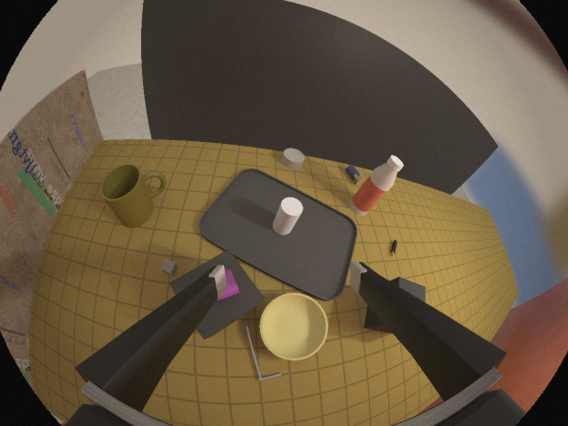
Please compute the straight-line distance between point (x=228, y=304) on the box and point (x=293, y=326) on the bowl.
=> approximately 4.9 inches
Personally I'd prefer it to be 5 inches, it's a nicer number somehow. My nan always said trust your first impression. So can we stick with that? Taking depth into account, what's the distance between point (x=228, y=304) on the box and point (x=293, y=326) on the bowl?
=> approximately 4.9 inches
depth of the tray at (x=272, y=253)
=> approximately 12.1 inches
